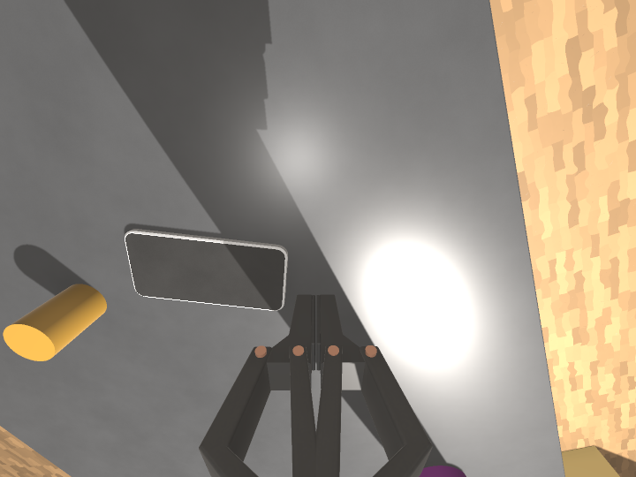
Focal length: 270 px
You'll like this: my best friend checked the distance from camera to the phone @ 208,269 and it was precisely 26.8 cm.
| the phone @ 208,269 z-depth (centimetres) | 26.8 |
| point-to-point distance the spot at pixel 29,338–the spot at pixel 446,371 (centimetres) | 42.7 |
